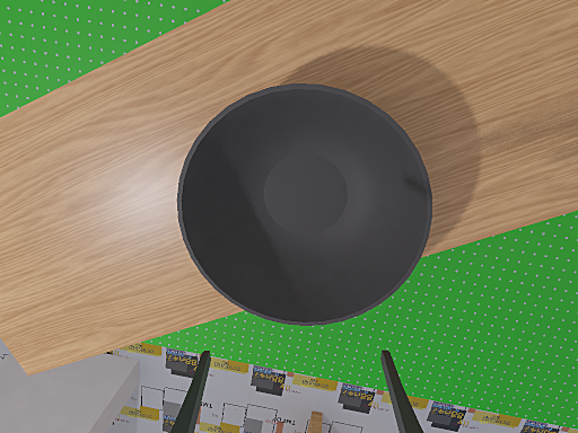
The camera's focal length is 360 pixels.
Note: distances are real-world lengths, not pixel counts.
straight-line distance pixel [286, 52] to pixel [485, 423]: 162.1 centimeters
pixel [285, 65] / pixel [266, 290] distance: 16 centimeters
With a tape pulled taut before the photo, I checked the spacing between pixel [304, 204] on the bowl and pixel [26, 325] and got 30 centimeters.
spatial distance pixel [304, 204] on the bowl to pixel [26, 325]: 30 centimeters
